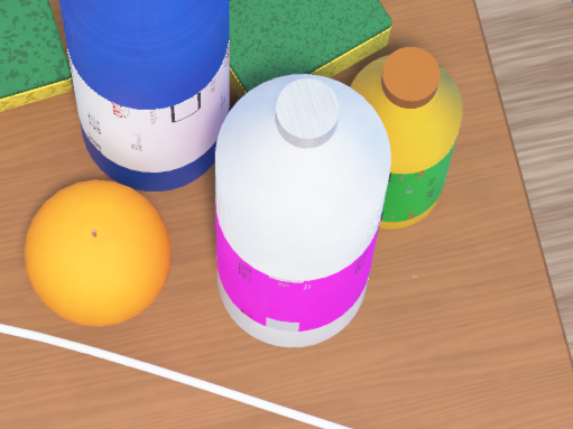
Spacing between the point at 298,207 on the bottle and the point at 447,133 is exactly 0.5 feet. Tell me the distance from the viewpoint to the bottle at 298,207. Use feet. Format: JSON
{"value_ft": 4.1}
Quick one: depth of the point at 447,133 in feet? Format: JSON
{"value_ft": 4.5}
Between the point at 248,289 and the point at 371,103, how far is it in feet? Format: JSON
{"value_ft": 0.4}
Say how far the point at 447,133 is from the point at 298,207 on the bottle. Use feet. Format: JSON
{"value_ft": 0.5}
